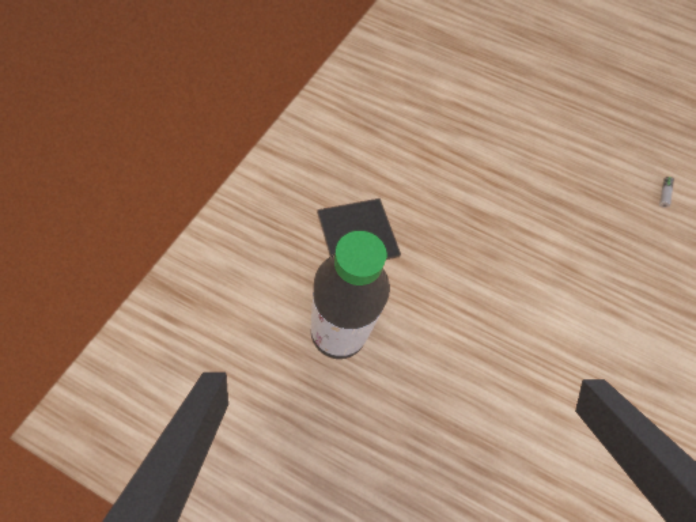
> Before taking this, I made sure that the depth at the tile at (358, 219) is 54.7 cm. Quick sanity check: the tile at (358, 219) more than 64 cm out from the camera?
no
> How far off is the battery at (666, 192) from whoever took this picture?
61.9 cm
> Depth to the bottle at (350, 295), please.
32.3 cm
